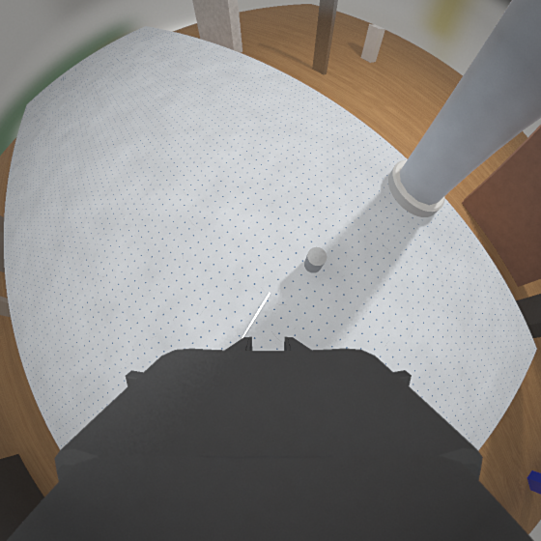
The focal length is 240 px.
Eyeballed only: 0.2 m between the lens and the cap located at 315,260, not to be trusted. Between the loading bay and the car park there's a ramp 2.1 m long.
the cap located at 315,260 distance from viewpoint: 0.237 m
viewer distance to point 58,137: 0.366 m
